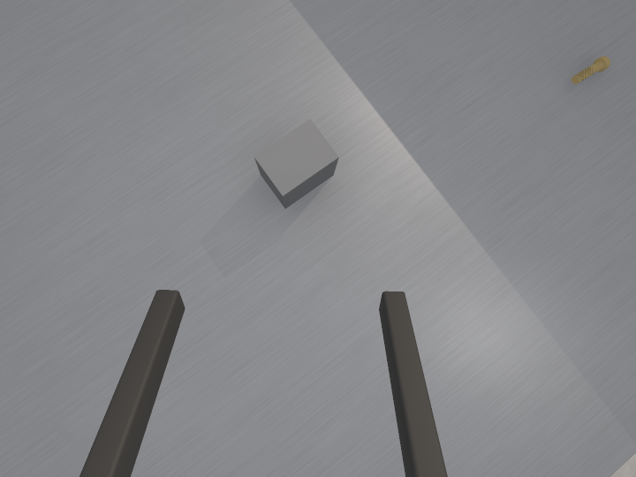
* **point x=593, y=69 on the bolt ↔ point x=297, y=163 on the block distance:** 218 mm
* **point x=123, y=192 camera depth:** 234 mm
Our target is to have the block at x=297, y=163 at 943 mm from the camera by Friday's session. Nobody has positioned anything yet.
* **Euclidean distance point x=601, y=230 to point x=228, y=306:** 251 mm
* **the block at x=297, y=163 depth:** 205 mm
